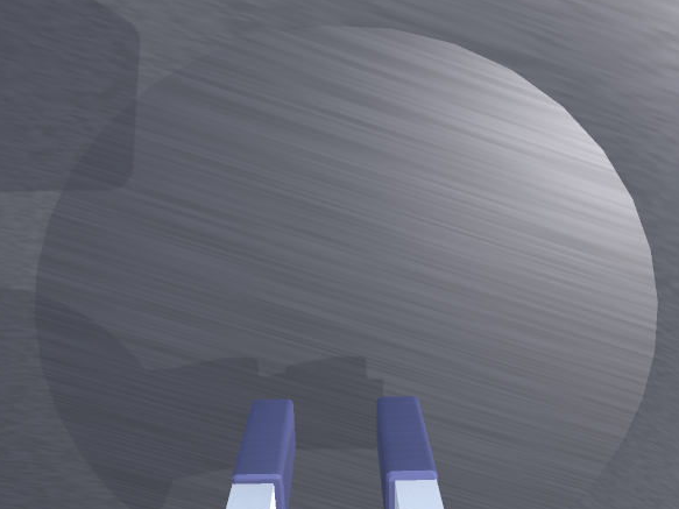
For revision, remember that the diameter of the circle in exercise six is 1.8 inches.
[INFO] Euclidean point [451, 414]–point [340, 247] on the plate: 2 inches
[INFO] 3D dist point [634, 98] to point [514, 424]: 3 inches
